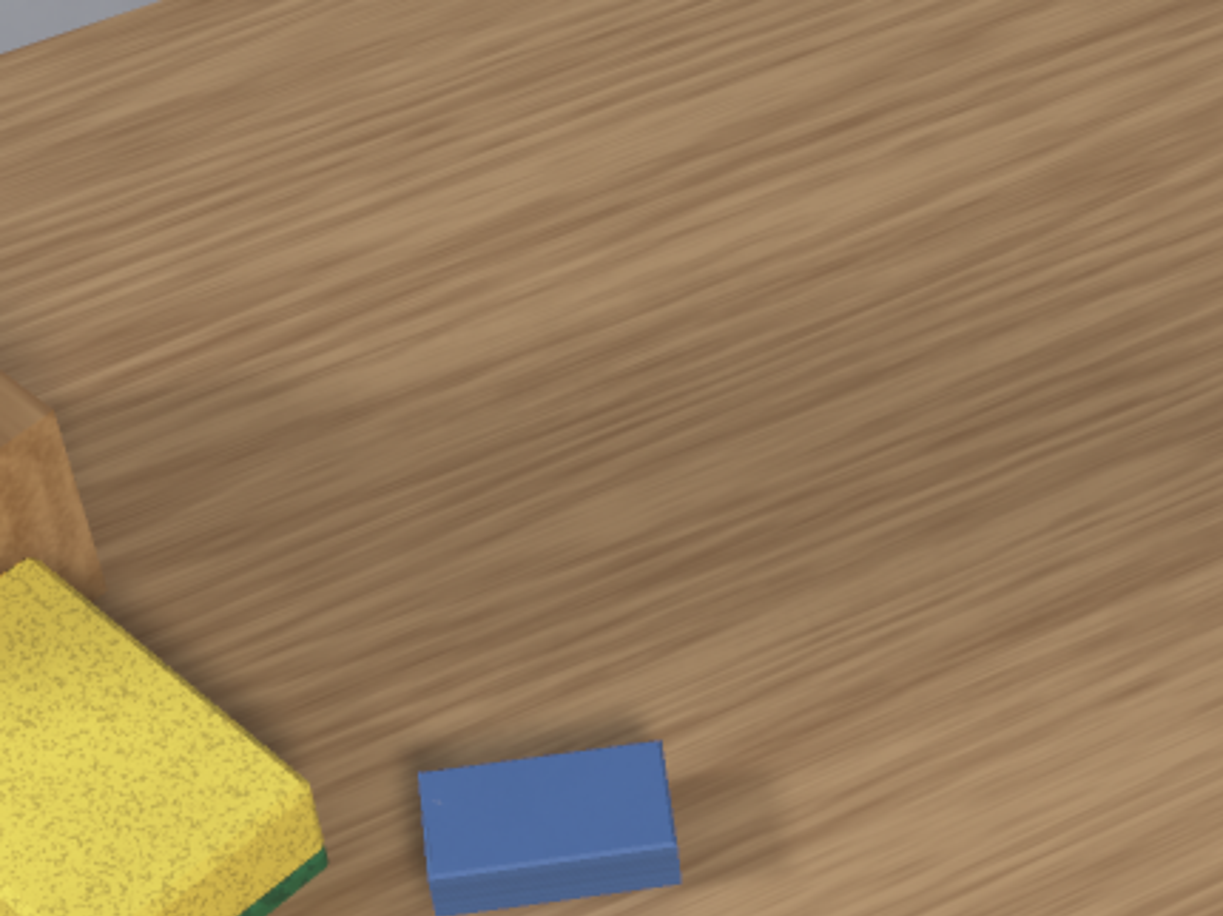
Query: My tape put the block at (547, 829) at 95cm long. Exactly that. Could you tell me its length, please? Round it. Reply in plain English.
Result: 95cm can't be right. It looks like about 5cm.
